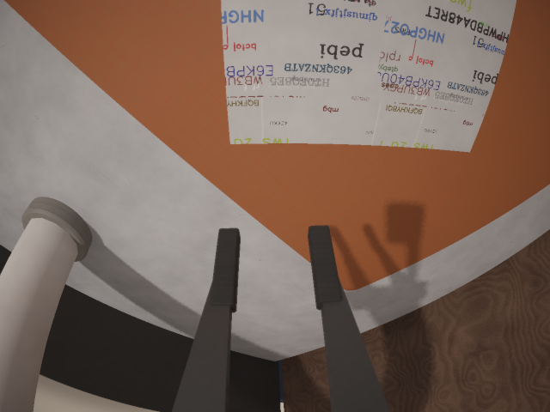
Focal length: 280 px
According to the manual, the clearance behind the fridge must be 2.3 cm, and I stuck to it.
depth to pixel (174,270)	31.9 cm
